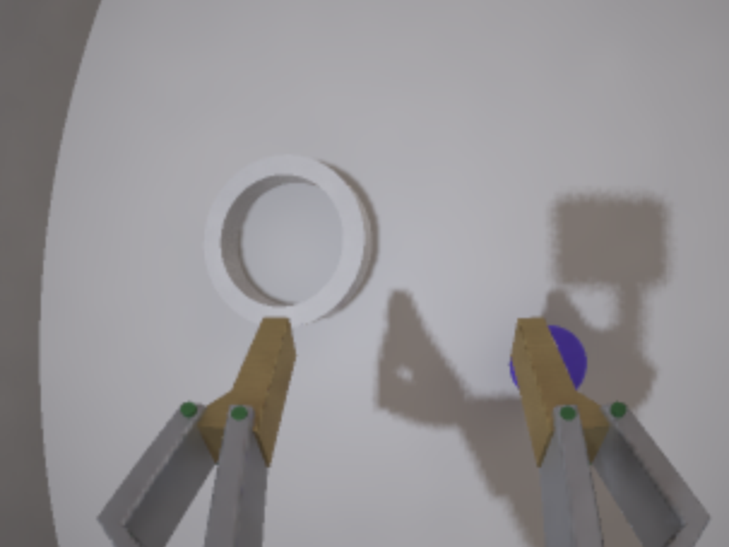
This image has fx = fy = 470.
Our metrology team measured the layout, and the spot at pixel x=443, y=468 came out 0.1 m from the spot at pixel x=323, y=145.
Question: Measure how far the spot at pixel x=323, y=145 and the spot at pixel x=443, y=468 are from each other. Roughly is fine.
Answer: 0.1 m, going by the figure you gave.

